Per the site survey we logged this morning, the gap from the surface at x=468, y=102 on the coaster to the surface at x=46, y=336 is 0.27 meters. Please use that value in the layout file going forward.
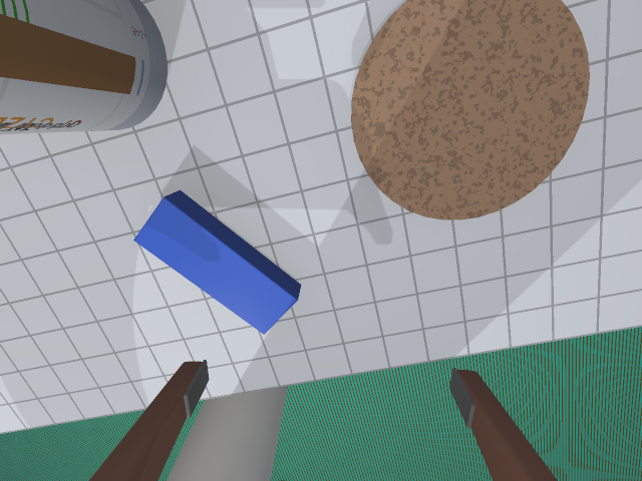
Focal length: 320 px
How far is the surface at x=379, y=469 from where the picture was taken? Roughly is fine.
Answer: 1.22 meters
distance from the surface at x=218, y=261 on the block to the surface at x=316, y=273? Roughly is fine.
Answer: 0.05 meters
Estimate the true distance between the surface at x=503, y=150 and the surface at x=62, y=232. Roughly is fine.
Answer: 0.23 meters
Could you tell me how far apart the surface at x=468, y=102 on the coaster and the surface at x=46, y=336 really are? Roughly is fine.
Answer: 0.27 meters
